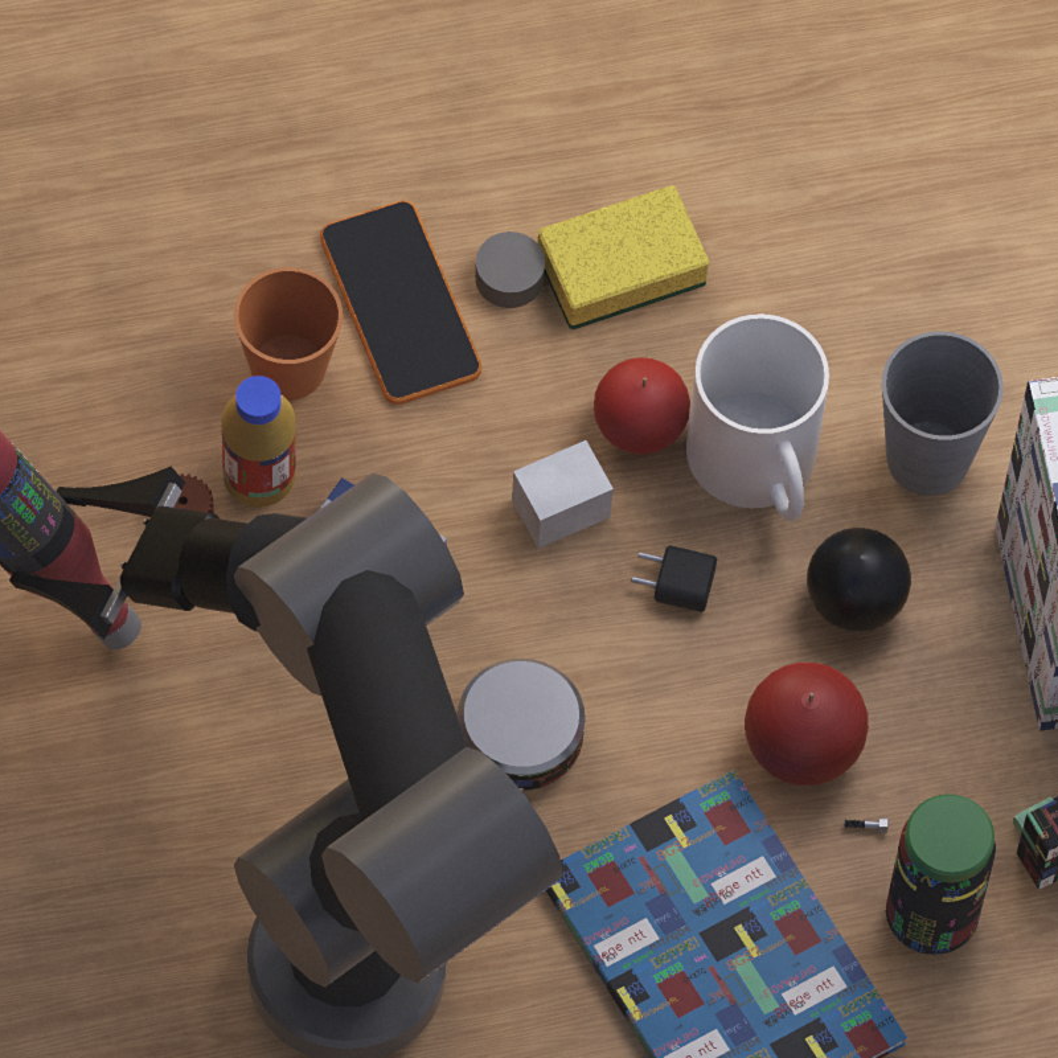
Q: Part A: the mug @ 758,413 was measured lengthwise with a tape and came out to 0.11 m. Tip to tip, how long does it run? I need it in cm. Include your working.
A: True span = 11.0 cm (your figure)
Answer: 11.0 cm
